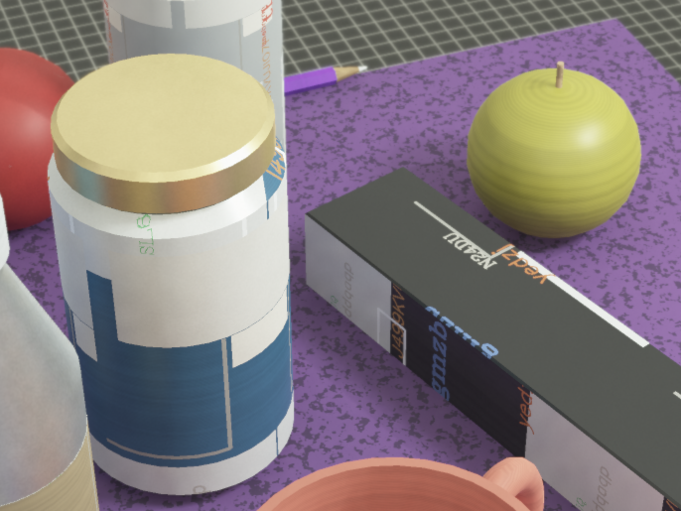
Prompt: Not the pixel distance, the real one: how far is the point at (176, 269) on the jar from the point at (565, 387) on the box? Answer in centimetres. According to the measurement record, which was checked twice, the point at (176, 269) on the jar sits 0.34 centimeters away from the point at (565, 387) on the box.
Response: 0.34 centimeters can't be right. It looks like about 13.7 centimeters.

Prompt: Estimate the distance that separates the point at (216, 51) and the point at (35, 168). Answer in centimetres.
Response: ~8.2 centimeters

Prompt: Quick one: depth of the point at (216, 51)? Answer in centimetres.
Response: ~63.7 centimeters

